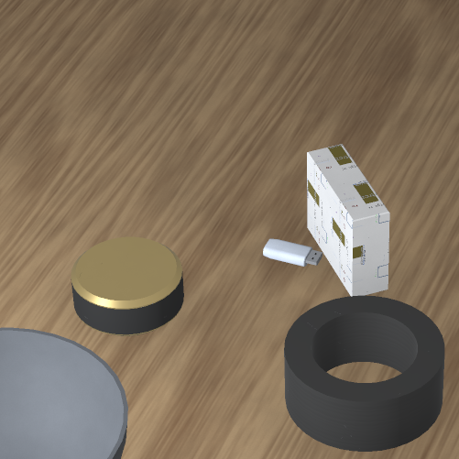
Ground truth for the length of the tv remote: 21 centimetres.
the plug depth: 157 centimetres
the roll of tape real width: 11 centimetres
